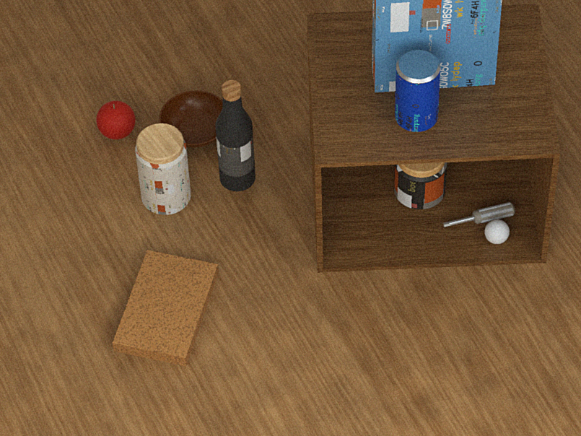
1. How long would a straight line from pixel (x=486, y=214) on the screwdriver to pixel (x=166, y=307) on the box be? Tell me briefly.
Roughly 1.8ft.
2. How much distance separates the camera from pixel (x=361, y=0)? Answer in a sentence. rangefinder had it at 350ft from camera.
It looks closer to 12.3ft, so I'd double-check that 350ft.
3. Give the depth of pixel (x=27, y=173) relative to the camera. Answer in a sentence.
Its depth is about 11.6ft.
